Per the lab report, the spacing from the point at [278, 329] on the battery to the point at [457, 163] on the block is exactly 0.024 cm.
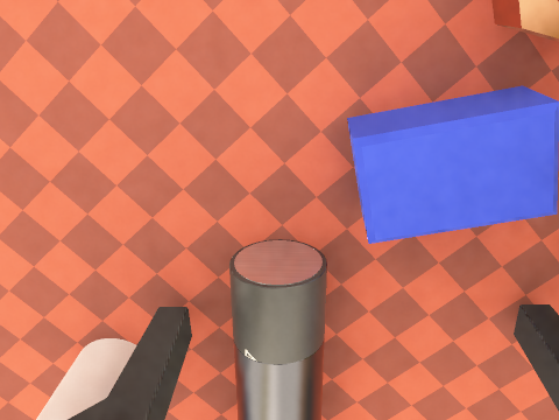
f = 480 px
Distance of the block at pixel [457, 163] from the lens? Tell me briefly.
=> Around 8.4 cm.
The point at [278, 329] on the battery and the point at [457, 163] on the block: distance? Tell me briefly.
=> 0.024 cm can't be right. It looks like about 4.7 cm.
